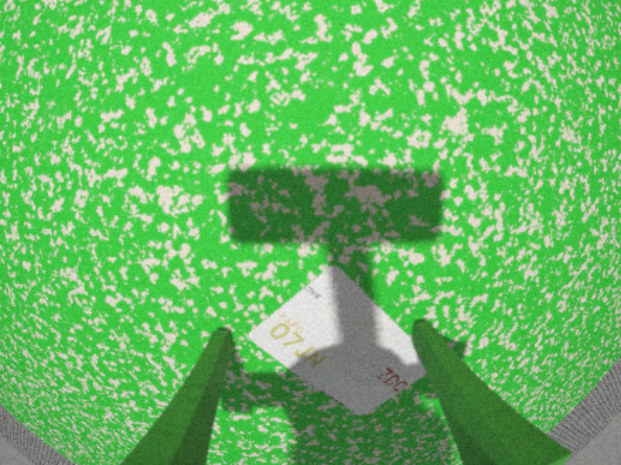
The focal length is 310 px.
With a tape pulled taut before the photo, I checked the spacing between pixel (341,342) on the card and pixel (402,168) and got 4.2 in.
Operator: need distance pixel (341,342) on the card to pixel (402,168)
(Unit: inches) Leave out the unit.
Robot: 4.2
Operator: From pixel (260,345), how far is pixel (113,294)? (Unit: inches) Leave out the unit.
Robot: 3.9
